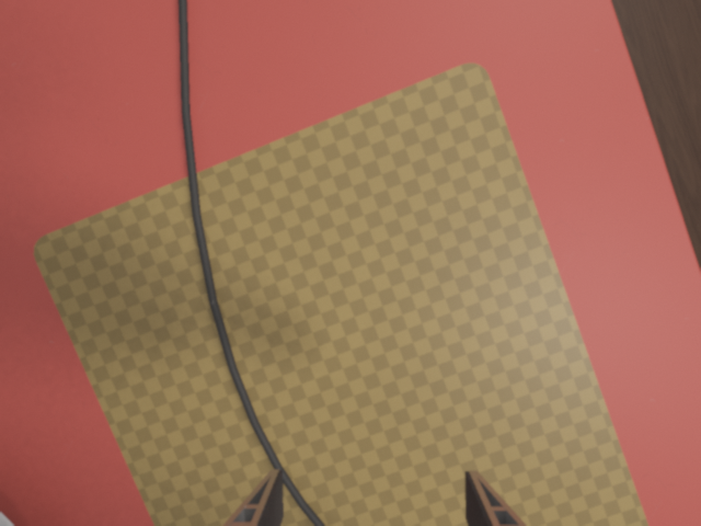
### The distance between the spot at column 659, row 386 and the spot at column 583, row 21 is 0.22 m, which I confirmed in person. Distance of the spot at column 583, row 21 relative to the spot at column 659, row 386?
0.22 m

